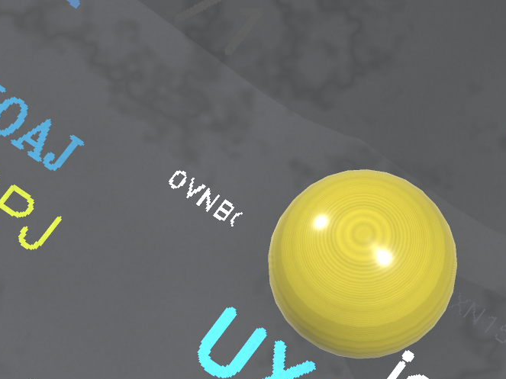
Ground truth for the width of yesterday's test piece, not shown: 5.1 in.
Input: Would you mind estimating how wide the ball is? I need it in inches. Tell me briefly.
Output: The width across the ball works out to 1.5 in.
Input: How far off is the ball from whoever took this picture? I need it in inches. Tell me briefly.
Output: Along the camera's viewing axis, the ball is 22.2 in out.
